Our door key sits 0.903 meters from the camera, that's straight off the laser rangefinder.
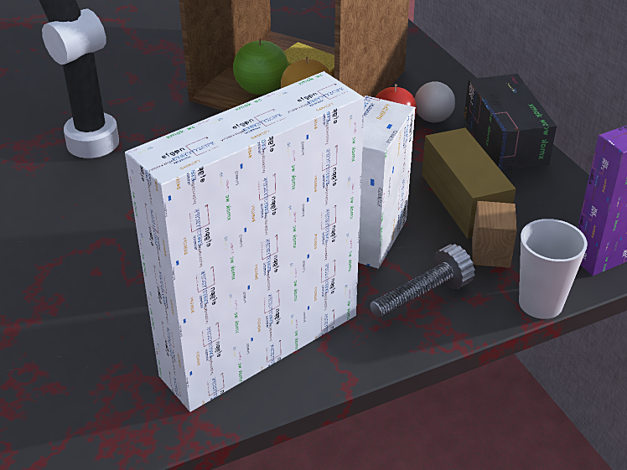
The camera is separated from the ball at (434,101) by 1.276 meters.
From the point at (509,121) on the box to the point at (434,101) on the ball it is 0.118 meters.
